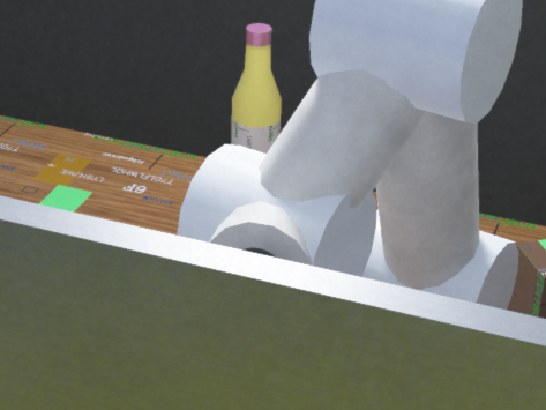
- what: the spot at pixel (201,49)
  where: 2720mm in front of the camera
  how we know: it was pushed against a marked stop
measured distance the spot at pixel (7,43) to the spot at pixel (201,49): 499mm.
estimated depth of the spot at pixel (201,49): 2720mm.
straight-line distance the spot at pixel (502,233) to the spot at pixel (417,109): 902mm.
